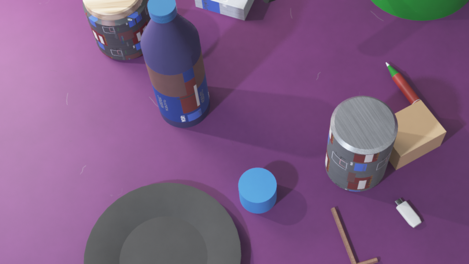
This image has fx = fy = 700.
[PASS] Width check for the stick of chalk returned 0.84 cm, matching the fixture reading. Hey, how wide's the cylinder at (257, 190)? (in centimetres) 4.4 centimeters
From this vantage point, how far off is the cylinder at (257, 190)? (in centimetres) 82.2 centimeters
